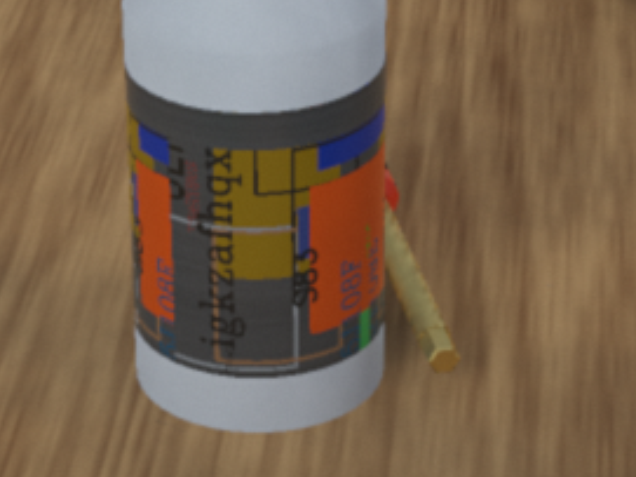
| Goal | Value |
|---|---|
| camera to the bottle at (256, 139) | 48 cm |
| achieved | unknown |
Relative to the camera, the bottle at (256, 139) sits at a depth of 66 cm.
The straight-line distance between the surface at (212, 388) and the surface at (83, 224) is 11 cm.
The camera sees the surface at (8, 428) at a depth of 70 cm.
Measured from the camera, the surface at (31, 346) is 73 cm away.
